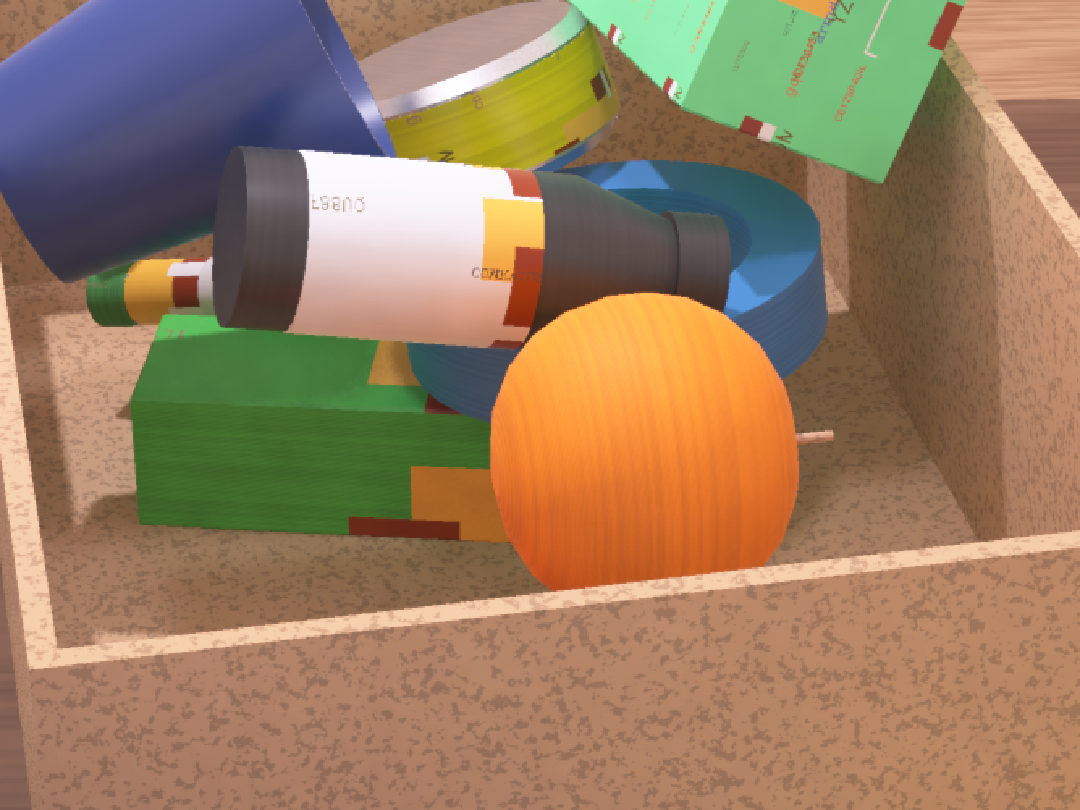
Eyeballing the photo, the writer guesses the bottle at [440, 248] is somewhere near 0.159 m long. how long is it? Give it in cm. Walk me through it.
Distance ≈ 89.9 cm
Opposite edges: (213, 234), (729, 277)
Span in the image = √((729 − 213)² + (277 − 234)²) = 518 px
Focal length ≈ 3690 px
True span = distance × span in the image ÷ focal length = 89.9 × 518 ÷ 3690 = 12.6 cm
